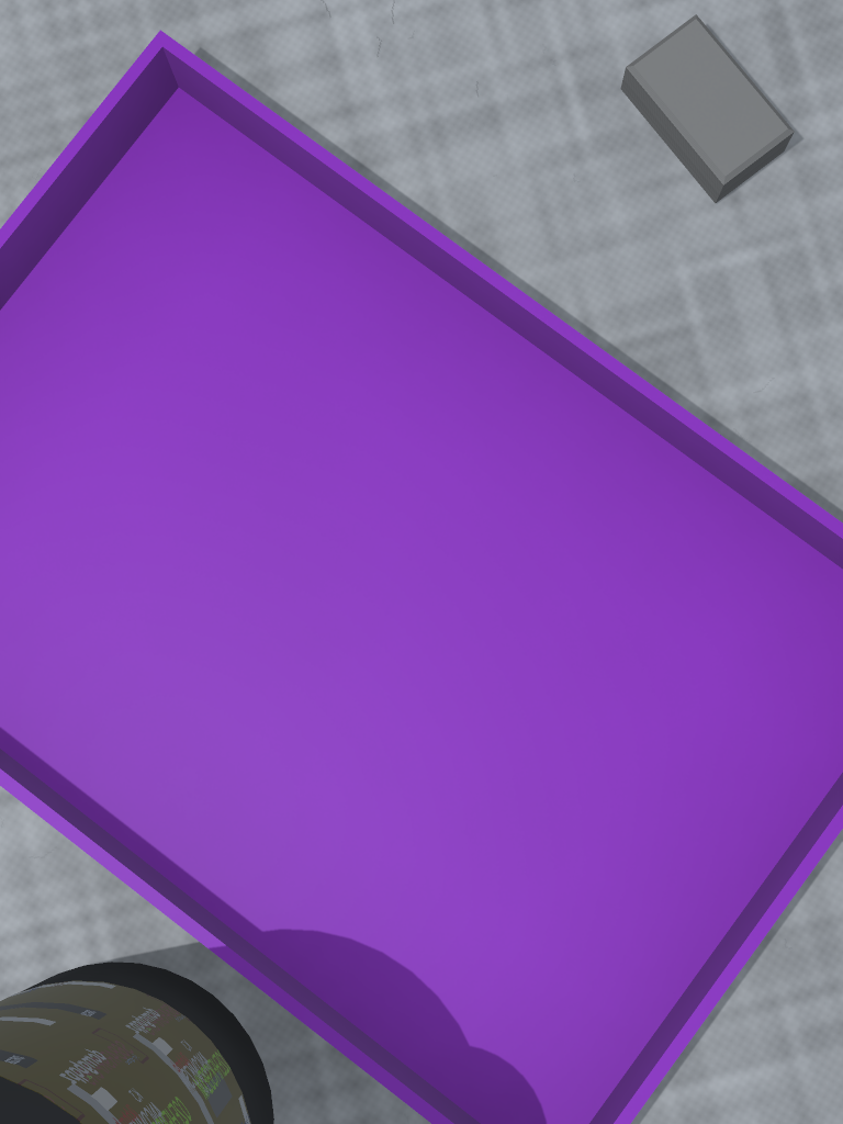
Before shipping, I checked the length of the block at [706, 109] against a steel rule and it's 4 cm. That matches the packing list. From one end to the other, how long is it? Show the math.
True size ≈ 4.0 cm, as given
No estimate is needed, so the answer is 4.0 cm.
